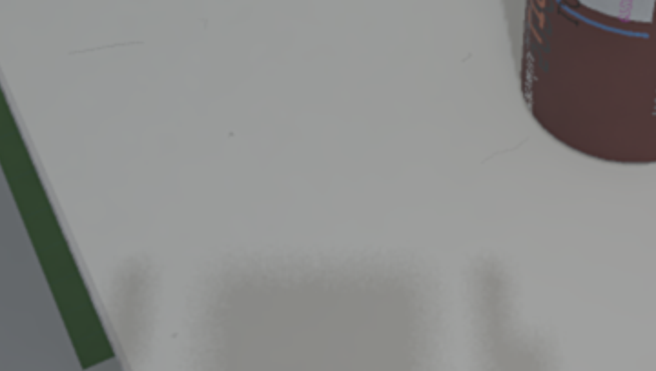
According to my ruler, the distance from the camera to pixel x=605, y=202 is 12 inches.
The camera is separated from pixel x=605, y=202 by 12 inches.
